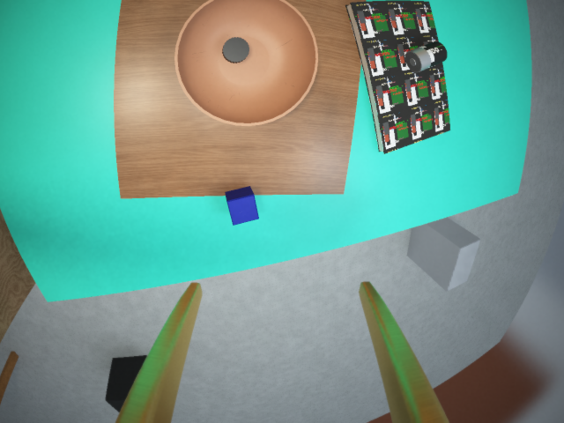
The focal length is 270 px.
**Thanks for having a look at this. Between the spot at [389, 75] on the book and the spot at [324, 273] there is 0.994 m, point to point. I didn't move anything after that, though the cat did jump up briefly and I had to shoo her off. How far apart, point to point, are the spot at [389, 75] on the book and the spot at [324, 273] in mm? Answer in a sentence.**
The direct distance between the spot at [389, 75] on the book and the spot at [324, 273] works out to 994 mm.

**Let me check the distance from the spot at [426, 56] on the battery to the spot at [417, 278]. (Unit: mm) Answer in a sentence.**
Measured point to point, the spot at [426, 56] on the battery and the spot at [417, 278] are 1410 mm apart.

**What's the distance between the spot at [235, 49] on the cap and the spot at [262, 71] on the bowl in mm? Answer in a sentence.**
Taking depth into account, the spot at [235, 49] on the cap and the spot at [262, 71] on the bowl are 33 mm apart.

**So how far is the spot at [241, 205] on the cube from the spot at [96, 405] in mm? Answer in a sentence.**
From the spot at [241, 205] on the cube to the spot at [96, 405] it is 2059 mm.

